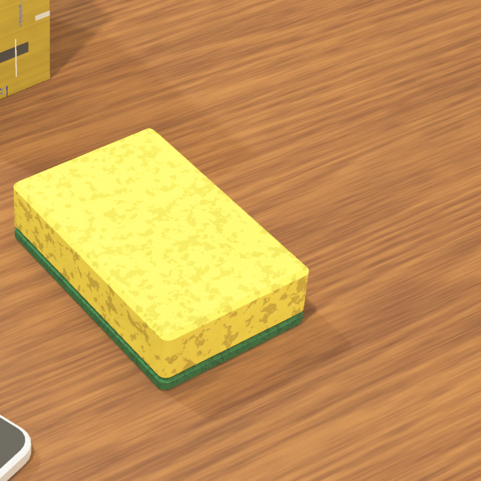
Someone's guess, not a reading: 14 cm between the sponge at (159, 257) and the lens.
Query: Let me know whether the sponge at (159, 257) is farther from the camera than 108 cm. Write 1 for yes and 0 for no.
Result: 0
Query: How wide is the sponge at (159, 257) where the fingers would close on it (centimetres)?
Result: 8 cm wide.
